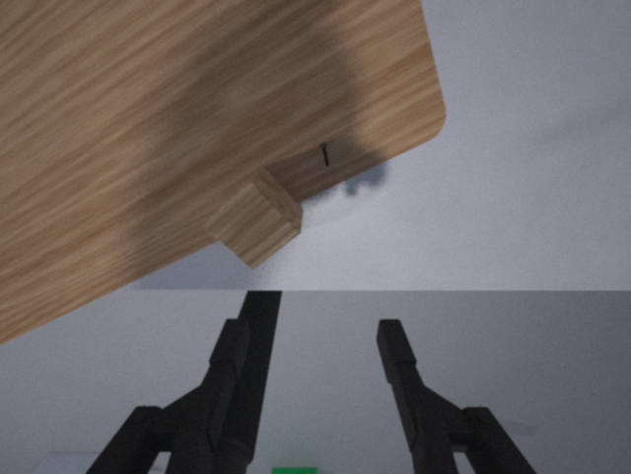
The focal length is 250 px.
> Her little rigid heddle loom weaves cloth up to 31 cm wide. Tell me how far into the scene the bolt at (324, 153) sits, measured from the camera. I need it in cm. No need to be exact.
approx. 19 cm
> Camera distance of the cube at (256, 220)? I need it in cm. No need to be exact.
approx. 17 cm
